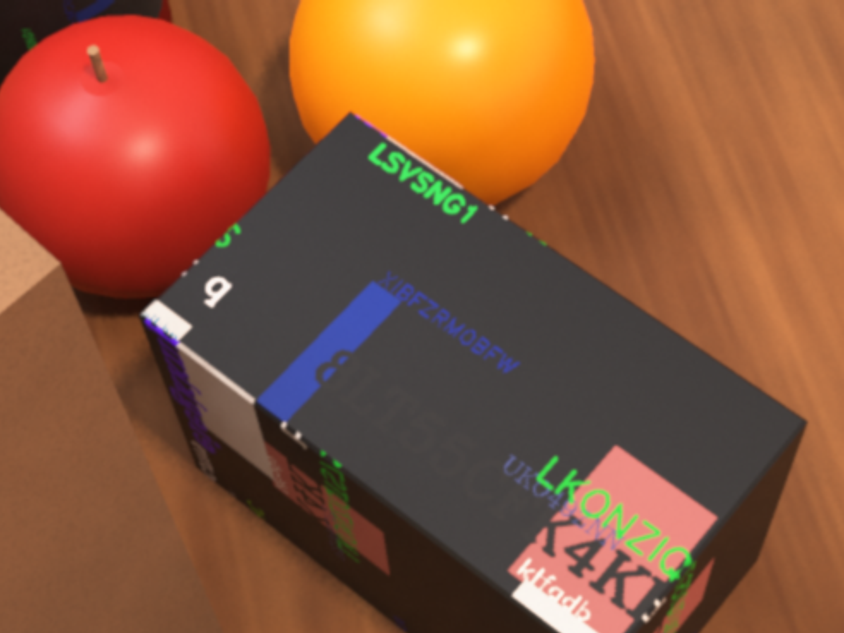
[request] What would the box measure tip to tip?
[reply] 0.135m.
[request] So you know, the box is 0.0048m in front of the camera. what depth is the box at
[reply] I think there's been a mix-up: it looks like 0.333m, not 0.0048m.
